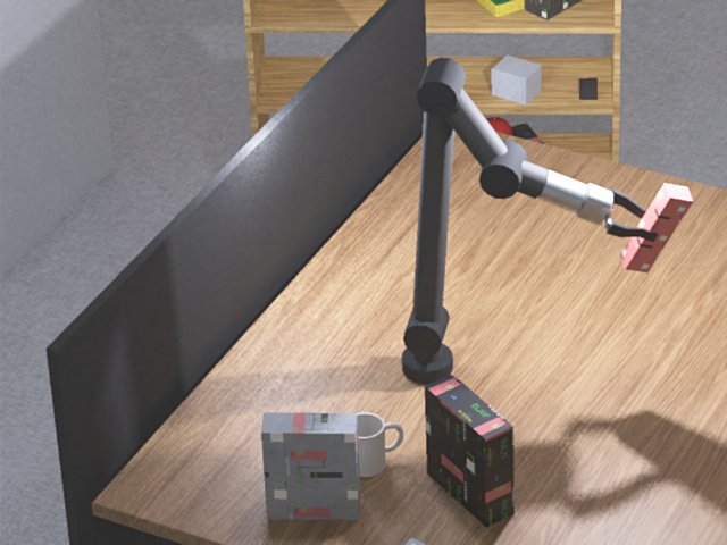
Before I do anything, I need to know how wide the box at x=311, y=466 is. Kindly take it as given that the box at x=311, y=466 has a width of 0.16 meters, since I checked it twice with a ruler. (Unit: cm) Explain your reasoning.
Actual size ≈ 16.0 cm, as given
No estimate is needed, so the answer is 16.0 cm.
